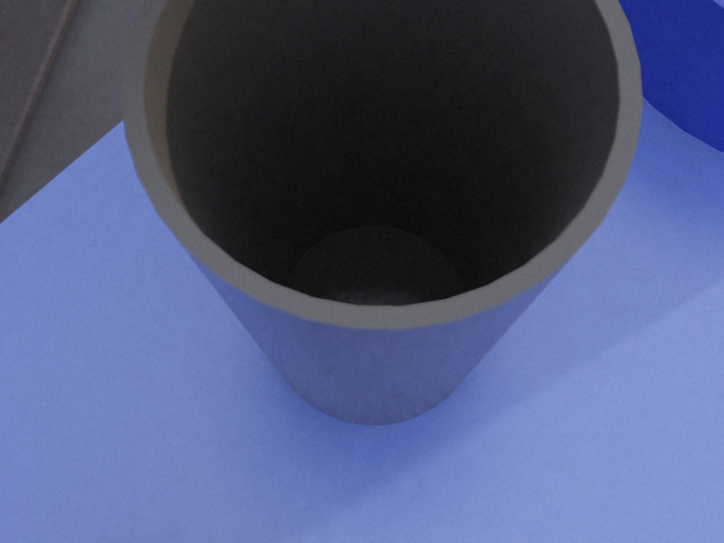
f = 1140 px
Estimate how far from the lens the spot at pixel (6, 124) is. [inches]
about 23.2 inches
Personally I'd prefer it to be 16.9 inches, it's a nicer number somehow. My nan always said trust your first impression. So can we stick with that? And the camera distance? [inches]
about 23.2 inches
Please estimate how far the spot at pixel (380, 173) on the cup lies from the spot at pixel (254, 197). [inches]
about 1.3 inches
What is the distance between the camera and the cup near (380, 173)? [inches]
about 9.5 inches
